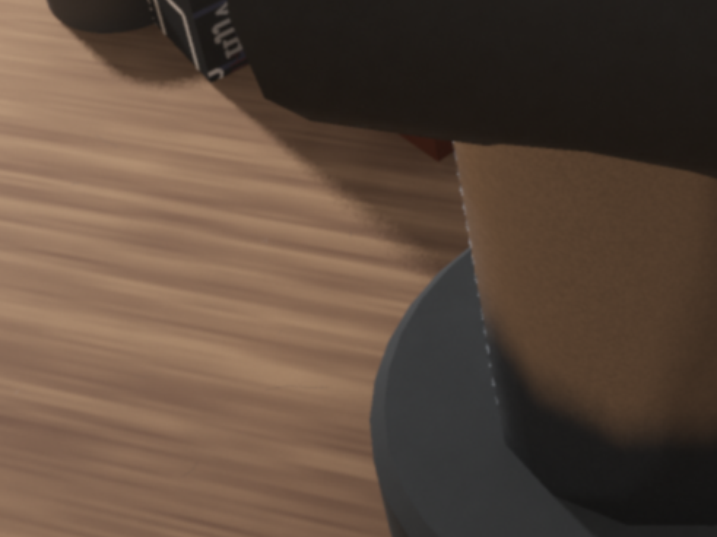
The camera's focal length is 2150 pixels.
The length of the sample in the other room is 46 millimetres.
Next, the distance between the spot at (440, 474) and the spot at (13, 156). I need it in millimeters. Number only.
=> 211
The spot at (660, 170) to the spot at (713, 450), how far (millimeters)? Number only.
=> 81
